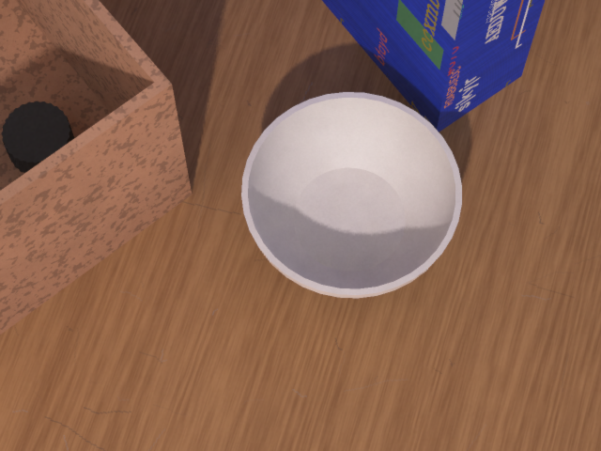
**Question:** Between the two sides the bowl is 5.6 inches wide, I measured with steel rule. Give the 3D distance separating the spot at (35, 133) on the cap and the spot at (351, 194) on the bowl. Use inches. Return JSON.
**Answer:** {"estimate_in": 8.6}

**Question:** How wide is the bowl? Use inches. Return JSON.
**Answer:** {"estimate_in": 5.6}

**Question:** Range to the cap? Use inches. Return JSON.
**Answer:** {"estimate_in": 38}

